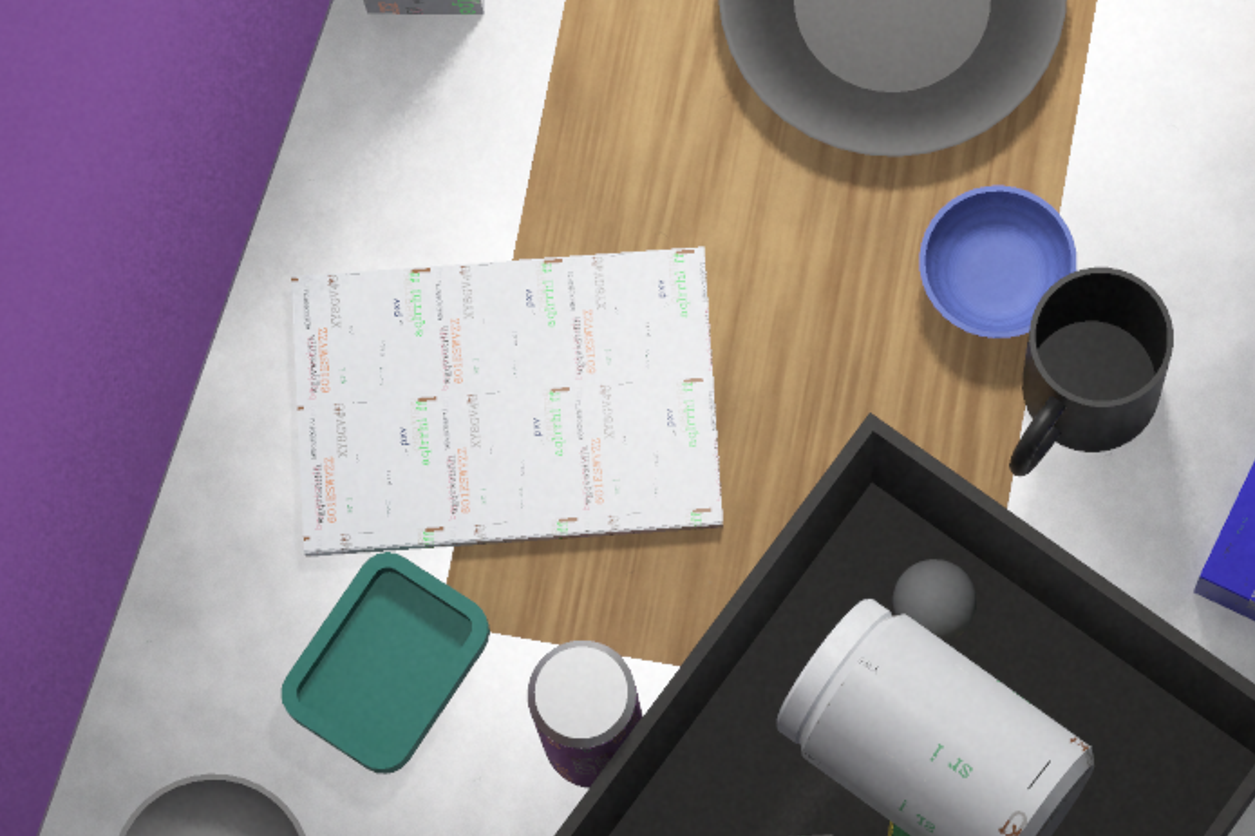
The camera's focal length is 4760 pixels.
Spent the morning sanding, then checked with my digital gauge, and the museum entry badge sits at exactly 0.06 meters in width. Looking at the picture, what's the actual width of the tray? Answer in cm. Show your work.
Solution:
Depth ≈ 242.7 cm
Opposite edges: (323, 620), (446, 704)
Size in pixels = sqrt((446 - 323)^2 + (704 - 620)^2) = 149 px
True size = depth * size in pixels / focal length = 242.7 * 149 / 4760 = 7.6 cm
